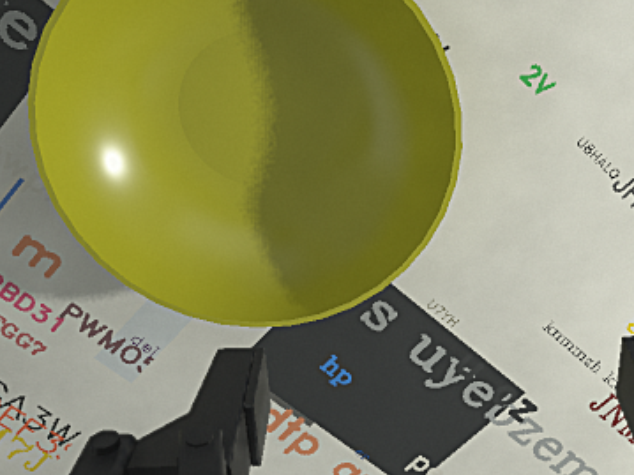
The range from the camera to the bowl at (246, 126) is 17.1 inches.
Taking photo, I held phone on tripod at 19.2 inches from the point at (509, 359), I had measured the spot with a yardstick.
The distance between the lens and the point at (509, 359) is 19.2 inches.
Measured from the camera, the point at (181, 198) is 17.5 inches away.
